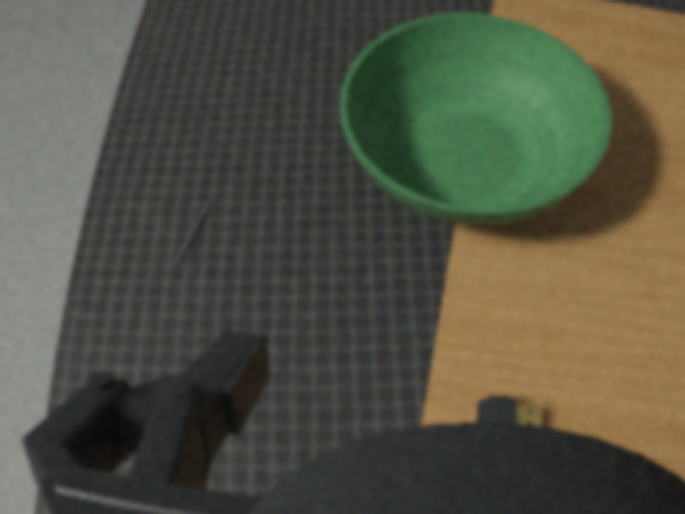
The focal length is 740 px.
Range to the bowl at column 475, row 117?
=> It's about 41.6cm away.
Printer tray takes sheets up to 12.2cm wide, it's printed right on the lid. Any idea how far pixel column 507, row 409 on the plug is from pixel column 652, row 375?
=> About 7.6cm apart.
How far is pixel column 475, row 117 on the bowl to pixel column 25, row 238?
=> Close to 111.4cm.
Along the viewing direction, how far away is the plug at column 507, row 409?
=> Roughly 31.8cm.
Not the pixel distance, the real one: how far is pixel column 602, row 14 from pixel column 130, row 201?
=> I'd say 33.5cm.
